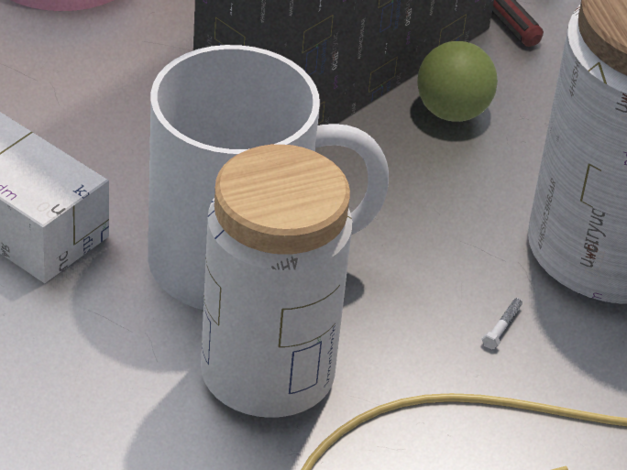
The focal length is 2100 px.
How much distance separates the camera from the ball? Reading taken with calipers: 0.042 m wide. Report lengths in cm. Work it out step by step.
Actual span = 4.2 cm (your figure)
Edges: (429, 53), (485, 109)
Apparent span = √((485 - 429)² + (109 - 53)²) = 79 px
Distance from the camera = focal length · actual span / apparent span = 2100 · 4.2 / 79 = 111.6 cm
